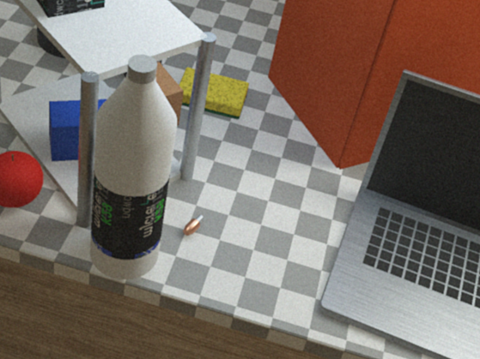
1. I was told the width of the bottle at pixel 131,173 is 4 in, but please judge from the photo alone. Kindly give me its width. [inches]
I'd estimate 3.3 in.
